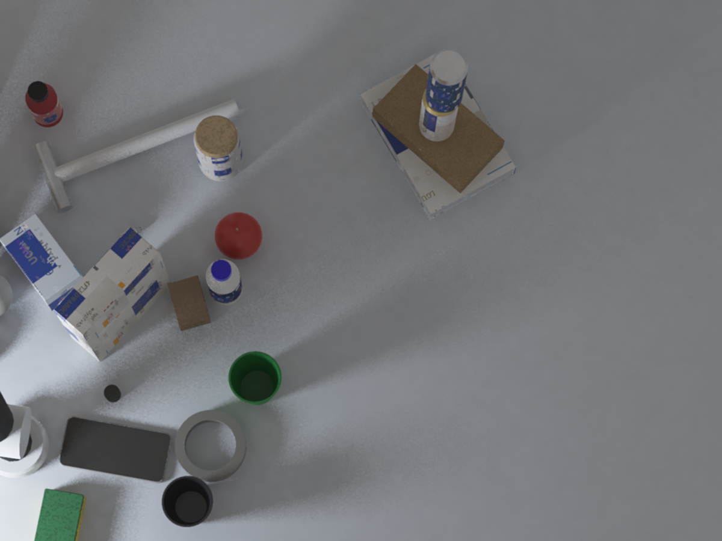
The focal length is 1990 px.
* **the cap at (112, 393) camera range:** 9.7 ft
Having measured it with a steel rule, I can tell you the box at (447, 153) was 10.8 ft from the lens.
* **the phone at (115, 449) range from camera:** 10.7 ft
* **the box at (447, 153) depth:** 10.8 ft
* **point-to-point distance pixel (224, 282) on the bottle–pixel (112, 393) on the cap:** 0.9 ft
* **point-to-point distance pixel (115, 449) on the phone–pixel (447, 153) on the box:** 2.4 ft
